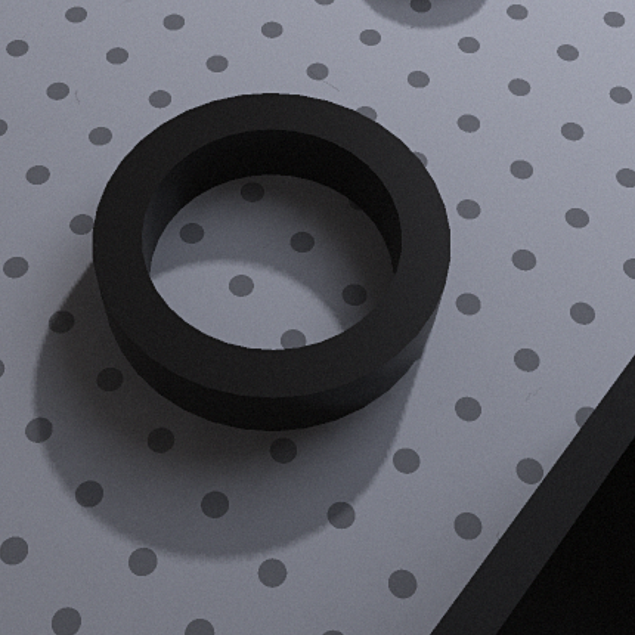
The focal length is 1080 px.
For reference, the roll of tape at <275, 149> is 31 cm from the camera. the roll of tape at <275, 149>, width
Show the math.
Distance from the camera = 31.0 cm (as stated)
Edge pixels: (93, 262), (449, 262)
Apparent span = 449 − 93 = 356 px
Physical span = distance from the camera × apparent span ÷ focal length = 31.0 × 356 ÷ 1080 = 10.2 cm
